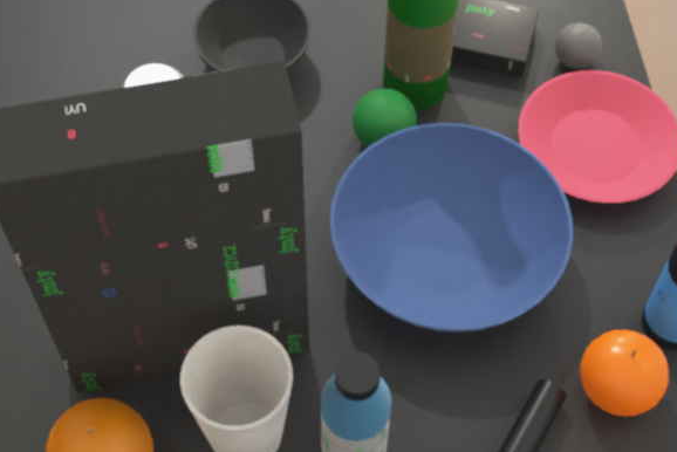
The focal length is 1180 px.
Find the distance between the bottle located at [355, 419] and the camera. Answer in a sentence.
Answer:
I'd estimate 81 cm.
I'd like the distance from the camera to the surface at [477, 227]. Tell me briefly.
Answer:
Roughly 102.3 cm from the viewpoint.
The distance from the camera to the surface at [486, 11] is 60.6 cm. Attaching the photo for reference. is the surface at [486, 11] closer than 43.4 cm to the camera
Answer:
no
